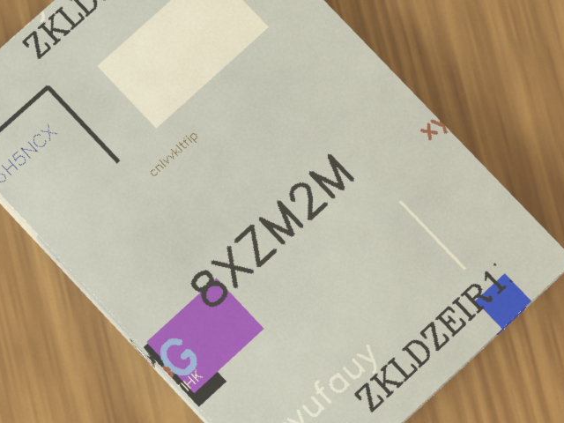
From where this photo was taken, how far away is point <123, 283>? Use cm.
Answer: I'd estimate 88.6 cm.
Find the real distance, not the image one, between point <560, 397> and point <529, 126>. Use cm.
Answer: My estimate is 9.1 cm.
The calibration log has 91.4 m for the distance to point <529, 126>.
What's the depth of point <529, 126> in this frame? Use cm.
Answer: About 91.4 cm, going by the photo. Is 91.4 m a typo?
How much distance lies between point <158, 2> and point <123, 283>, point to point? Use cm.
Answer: Around 9.4 cm, point to point.
